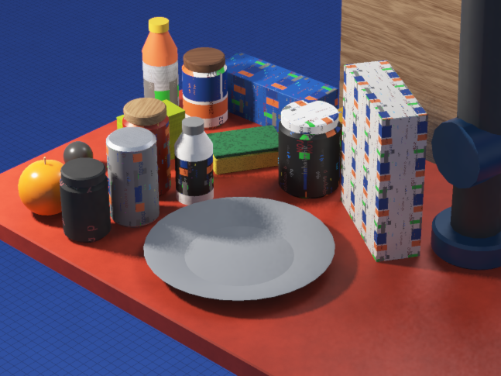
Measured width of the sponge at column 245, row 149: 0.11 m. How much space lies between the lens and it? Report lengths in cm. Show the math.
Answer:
Physical size = 11.0 cm (your figure)
Edge pixels: (213, 154), (278, 144)
Apparent size = √((278 − 213)² + (154 − 144)²) = 66 px
Focal length ≈ 1430 px
Distance from the camera = focal length × physical size / apparent size = 1430 × 11.0 / 66 = 238.3 cm
